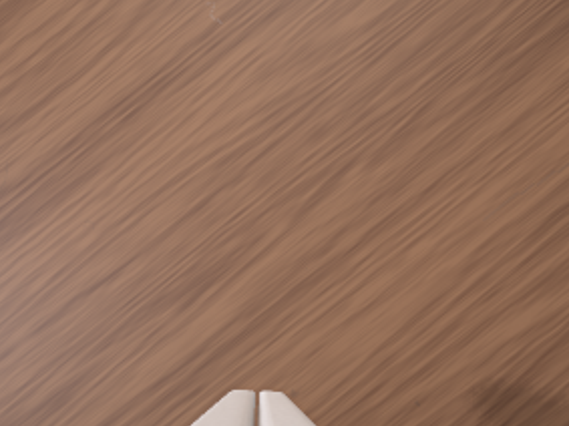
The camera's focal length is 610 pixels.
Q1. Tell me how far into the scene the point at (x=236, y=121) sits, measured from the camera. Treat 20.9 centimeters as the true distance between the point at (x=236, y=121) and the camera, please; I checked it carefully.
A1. 20.9 centimeters

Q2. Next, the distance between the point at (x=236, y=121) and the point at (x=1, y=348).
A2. around 11.2 centimeters

